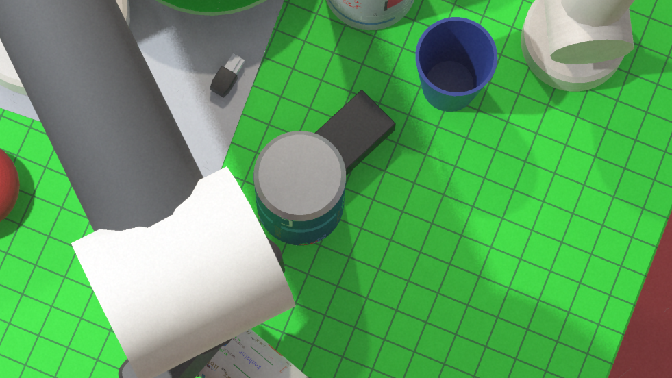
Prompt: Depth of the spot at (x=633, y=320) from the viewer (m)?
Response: about 2.68 m

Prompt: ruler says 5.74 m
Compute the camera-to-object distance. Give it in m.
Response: 5.74 m

